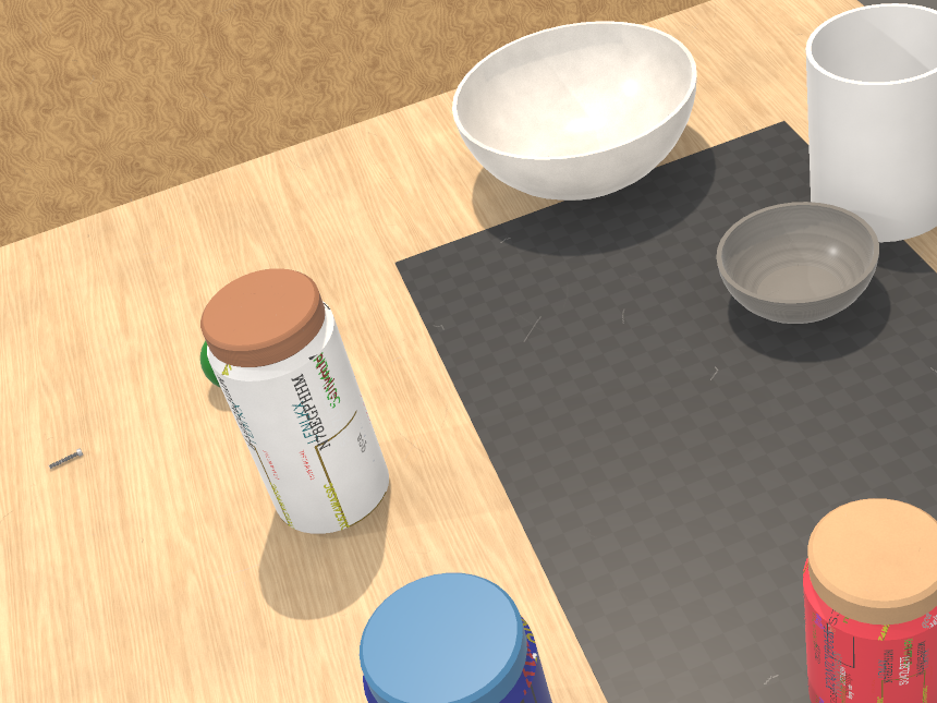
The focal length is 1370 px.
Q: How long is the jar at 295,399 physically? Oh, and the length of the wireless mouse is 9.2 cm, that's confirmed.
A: That's around 15 cm.
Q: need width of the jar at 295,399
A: About 7 cm.
